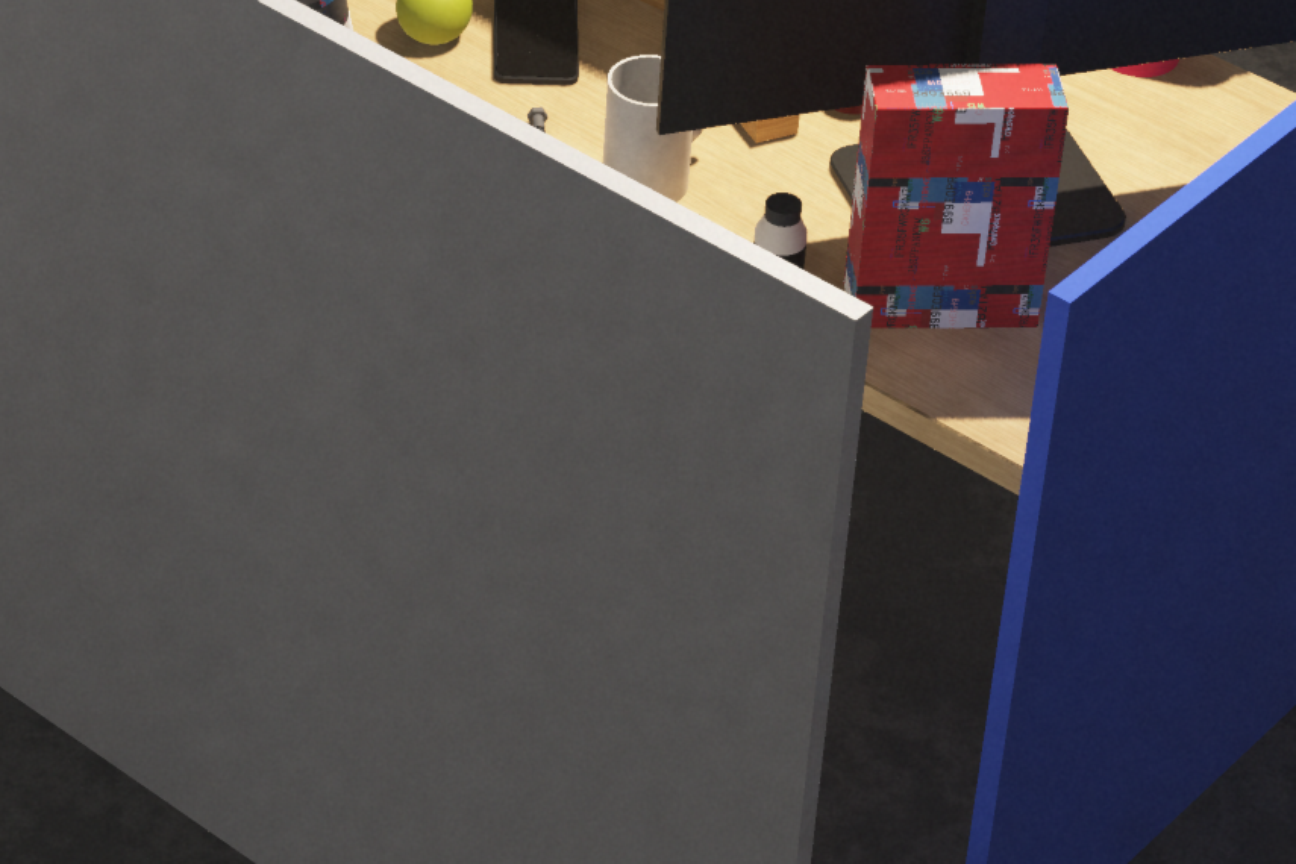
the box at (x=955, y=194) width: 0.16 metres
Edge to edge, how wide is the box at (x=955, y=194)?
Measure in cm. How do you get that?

Actual span ≈ 16.0 cm (as stated)
Answer: 16.0 cm
